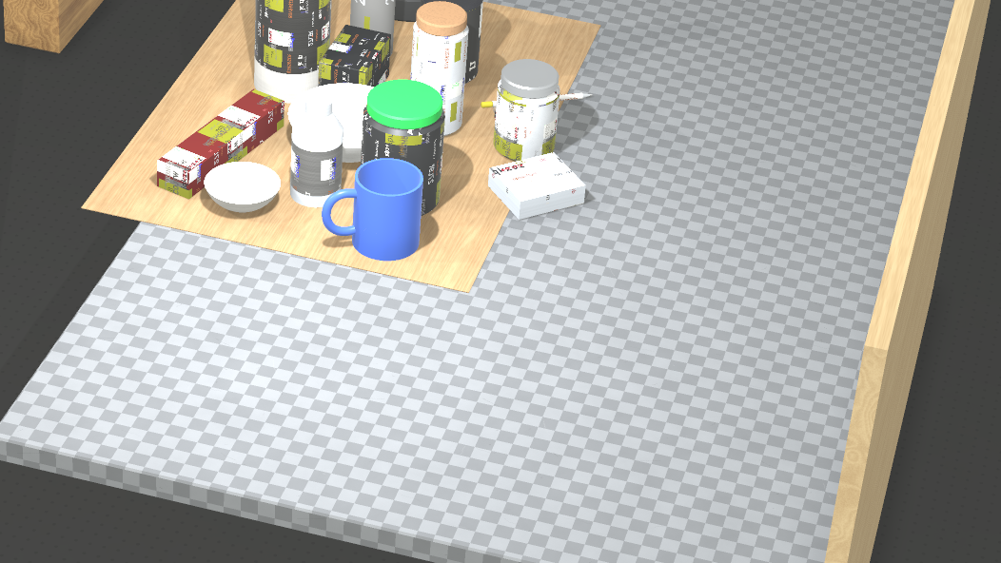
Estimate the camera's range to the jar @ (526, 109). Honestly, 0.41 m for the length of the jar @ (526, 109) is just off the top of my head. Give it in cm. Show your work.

True size ≈ 11.4 cm
Opposite edges: (522, 158), (531, 59)
Size in pixels = √((531 - 522)² + (158 - 59)²) = 99 px
Focal length ≈ 2630 px
Distance from the camera = focal length · true size / size in pixels = 2630 · 11.4 / 99 = 302.8 cm
